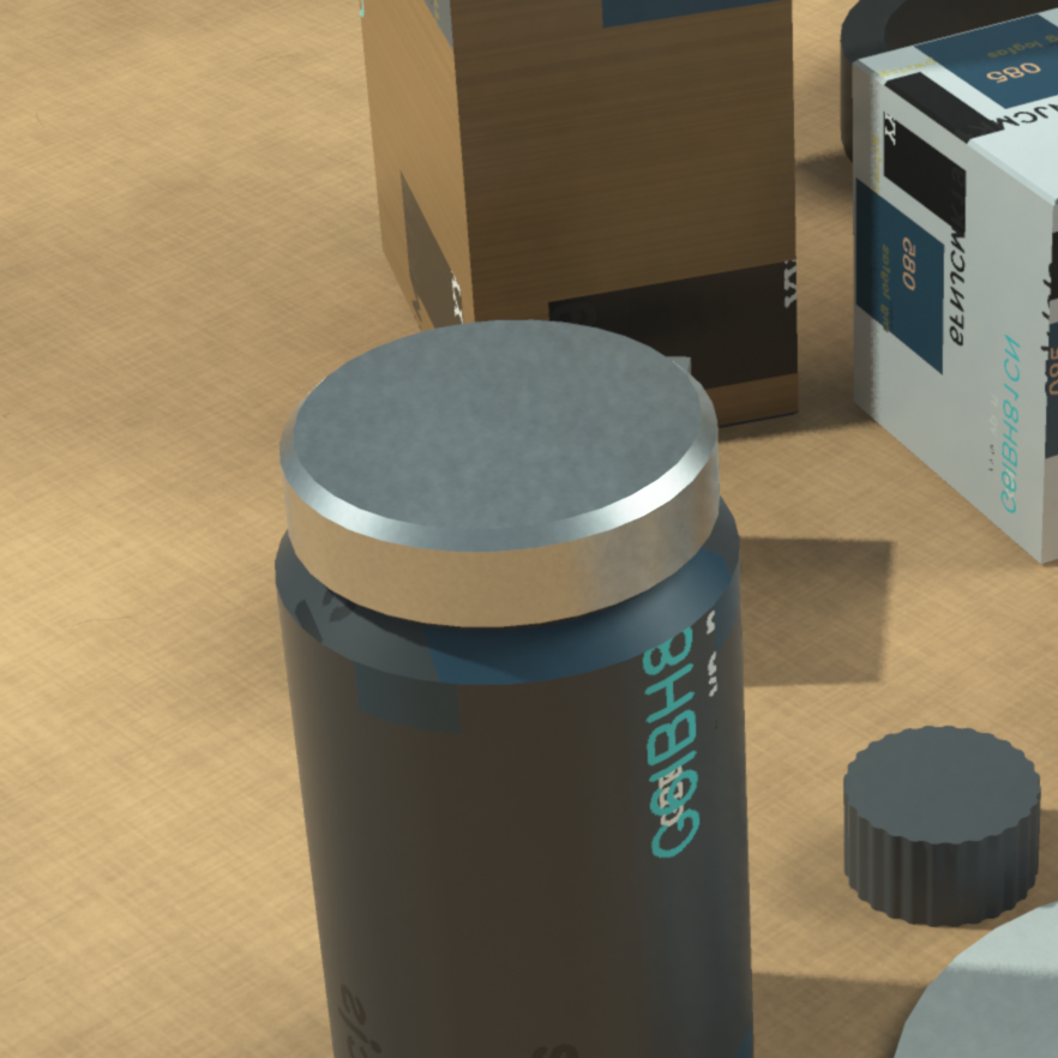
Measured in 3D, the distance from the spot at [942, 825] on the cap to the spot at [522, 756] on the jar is 11cm.
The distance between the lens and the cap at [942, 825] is 50cm.
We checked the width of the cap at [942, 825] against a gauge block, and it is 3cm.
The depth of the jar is 40cm.
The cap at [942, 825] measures 3cm across.
